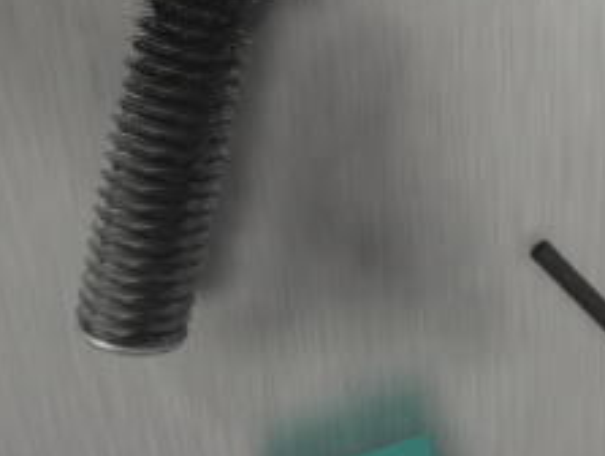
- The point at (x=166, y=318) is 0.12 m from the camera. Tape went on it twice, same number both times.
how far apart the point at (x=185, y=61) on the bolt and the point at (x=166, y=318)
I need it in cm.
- about 4.3 cm
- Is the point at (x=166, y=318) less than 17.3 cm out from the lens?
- yes
